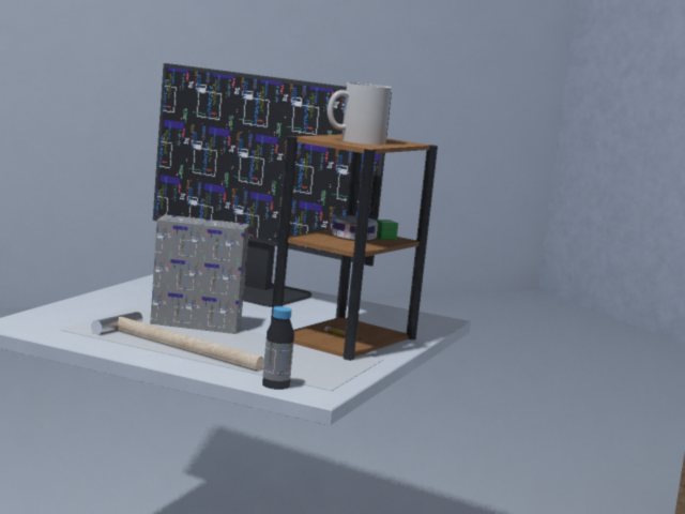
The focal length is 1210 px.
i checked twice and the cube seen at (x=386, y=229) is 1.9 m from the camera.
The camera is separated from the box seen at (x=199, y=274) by 1.86 m.
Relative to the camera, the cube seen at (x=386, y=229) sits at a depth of 1.9 m.
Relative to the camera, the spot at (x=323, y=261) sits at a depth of 4.73 m.
